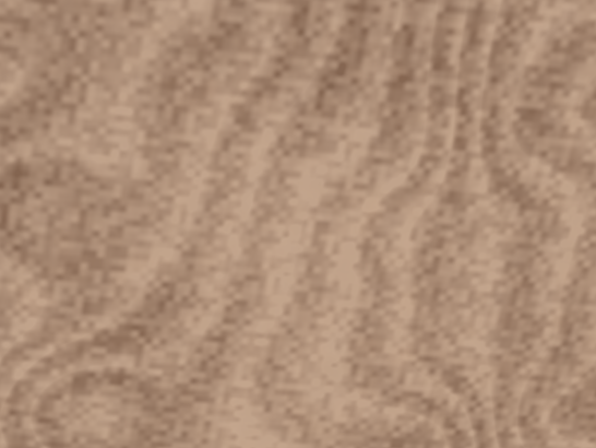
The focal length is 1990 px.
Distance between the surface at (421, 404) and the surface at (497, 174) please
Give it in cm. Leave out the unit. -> 4.1
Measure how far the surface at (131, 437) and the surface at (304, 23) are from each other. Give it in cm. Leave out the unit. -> 7.2
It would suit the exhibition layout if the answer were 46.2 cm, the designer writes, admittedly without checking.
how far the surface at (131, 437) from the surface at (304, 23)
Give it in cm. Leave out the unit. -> 7.2
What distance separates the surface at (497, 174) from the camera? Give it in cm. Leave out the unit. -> 28.9
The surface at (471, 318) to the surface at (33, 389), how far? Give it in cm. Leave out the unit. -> 6.7
